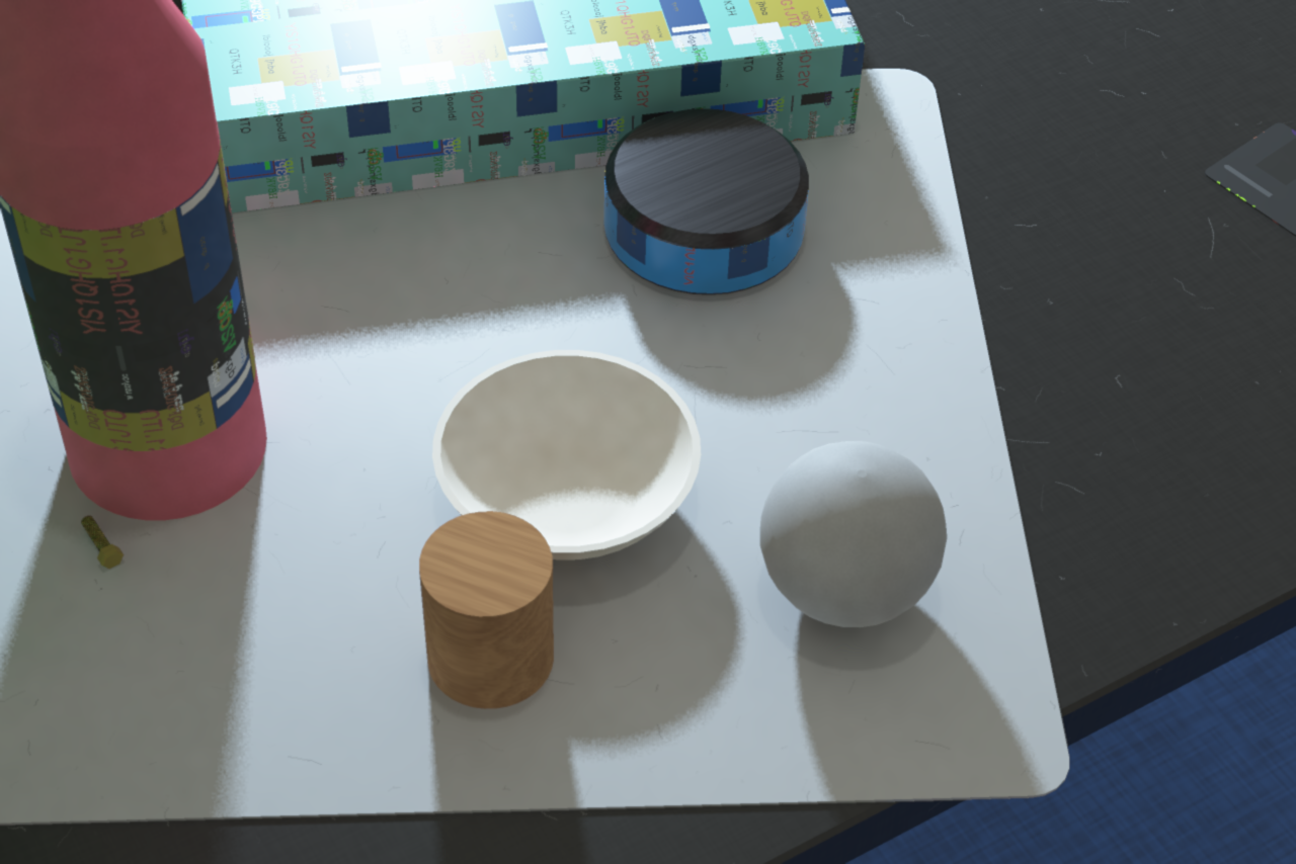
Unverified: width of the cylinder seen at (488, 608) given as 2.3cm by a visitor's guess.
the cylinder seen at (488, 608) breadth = 4.4cm
